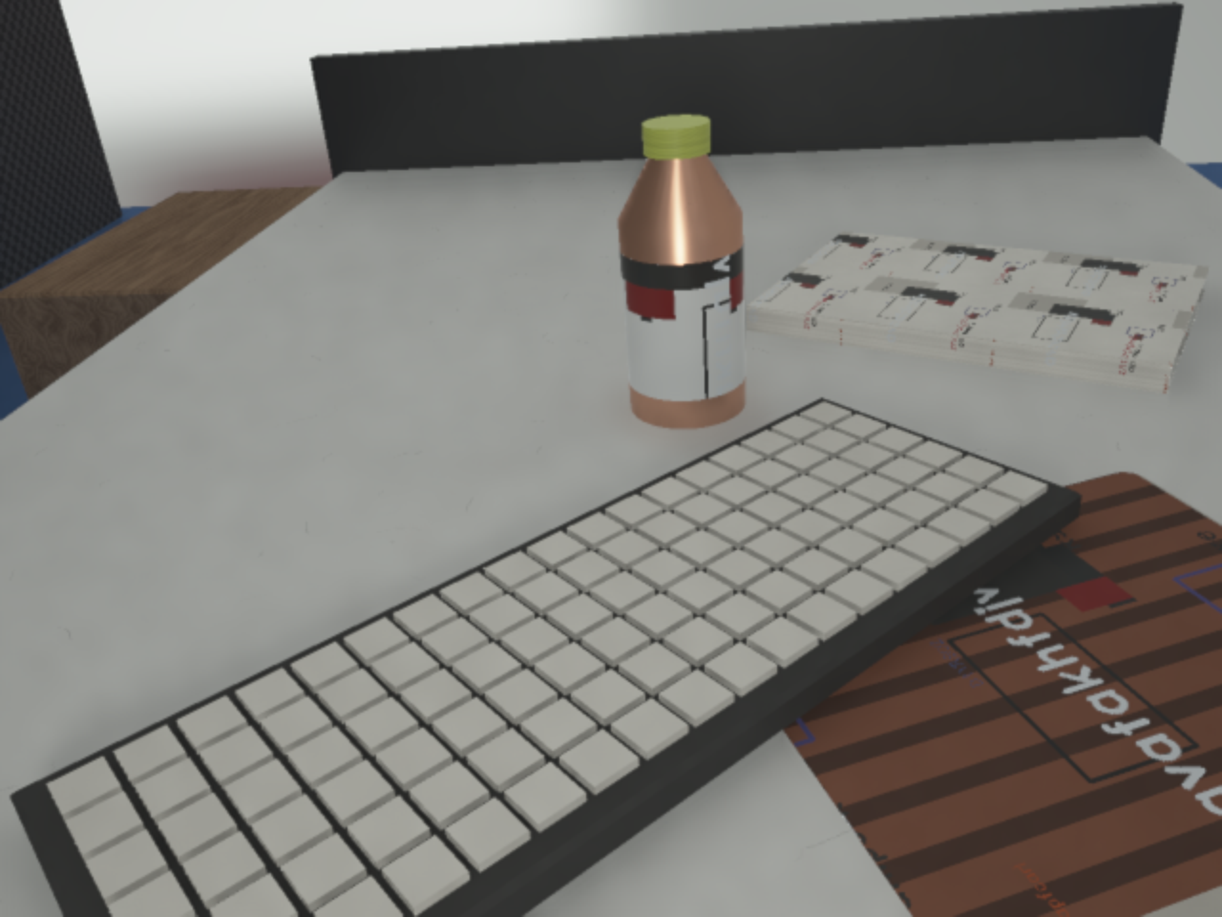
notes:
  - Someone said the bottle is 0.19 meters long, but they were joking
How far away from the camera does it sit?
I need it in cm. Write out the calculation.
Physical size ≈ 14.3 cm
Edges: (675, 115), (689, 428)
Apparent size = √((689 - 675)² + (428 - 115)²) = 313 px
Focal length ≈ 1070 px
Depth = focal length · physical size / apparent size = 1070 · 14.3 / 313 = 48.9 cm
